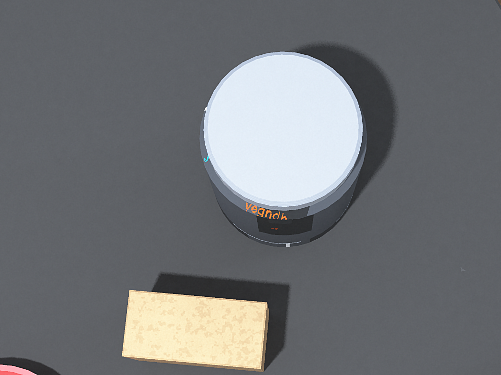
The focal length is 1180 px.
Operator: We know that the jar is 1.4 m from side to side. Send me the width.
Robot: Roughly 0.077 m. The 1.4 m figure must have the wrong number or unit.
